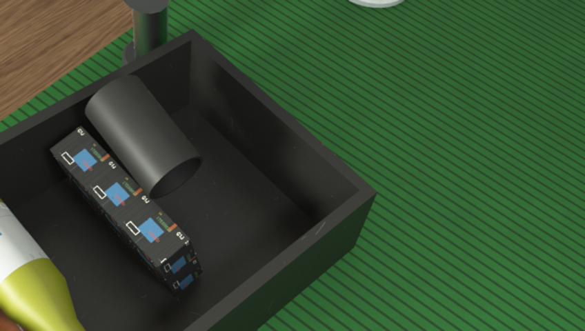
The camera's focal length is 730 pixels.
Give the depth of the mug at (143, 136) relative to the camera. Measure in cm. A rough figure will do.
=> That's 71 centimeters.
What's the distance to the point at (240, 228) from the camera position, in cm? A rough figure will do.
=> Depth: 85 centimeters.
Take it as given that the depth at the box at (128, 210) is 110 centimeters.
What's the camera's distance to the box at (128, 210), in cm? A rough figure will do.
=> It's 110 centimeters.
